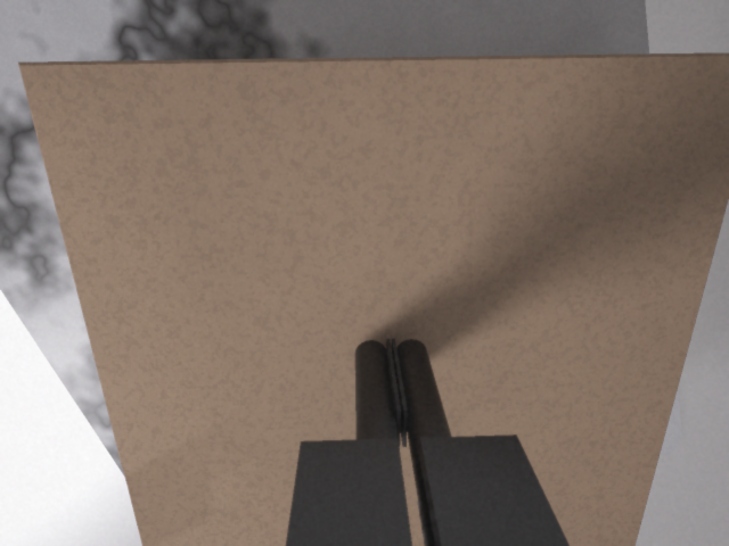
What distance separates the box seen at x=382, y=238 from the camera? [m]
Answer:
0.126
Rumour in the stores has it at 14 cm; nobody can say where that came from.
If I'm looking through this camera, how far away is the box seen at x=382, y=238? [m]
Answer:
0.126
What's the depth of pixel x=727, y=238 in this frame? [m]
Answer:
0.209
